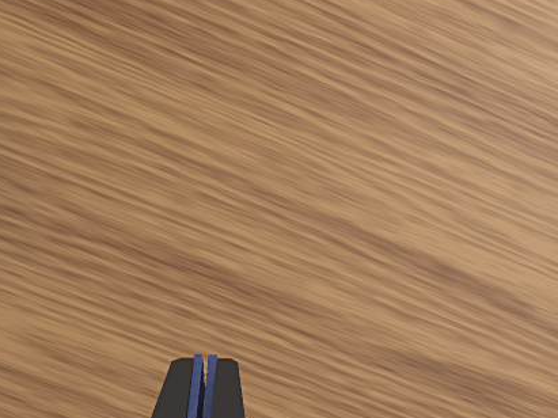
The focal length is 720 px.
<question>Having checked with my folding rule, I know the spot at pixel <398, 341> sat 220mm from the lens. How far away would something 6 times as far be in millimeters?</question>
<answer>That would be 1320mm.</answer>
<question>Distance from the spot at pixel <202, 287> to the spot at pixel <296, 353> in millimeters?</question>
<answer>I get 34mm.</answer>
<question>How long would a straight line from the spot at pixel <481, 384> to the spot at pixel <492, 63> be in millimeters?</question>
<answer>102mm</answer>
